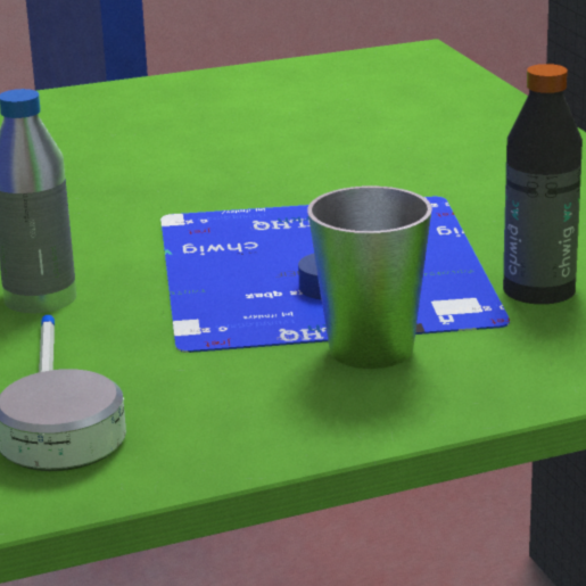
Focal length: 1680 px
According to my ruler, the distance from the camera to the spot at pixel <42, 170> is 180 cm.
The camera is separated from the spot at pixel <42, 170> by 180 cm.
